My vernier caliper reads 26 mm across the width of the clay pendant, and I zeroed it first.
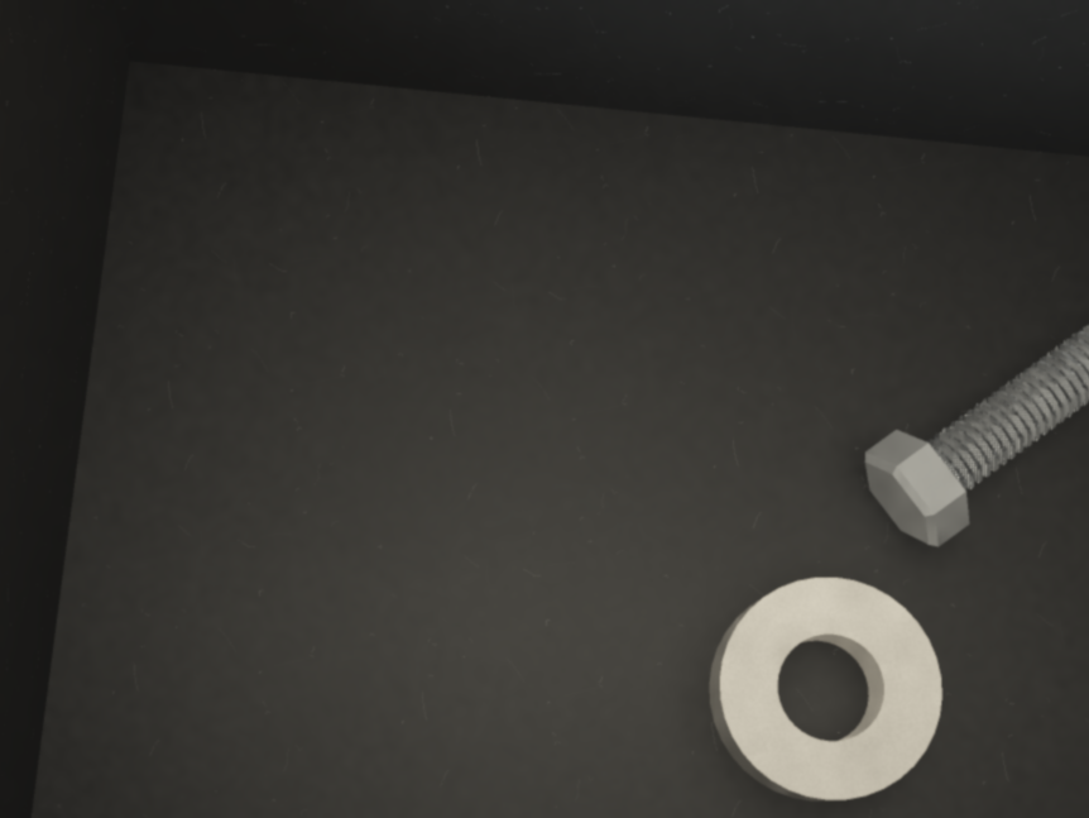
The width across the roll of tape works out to 69 mm.
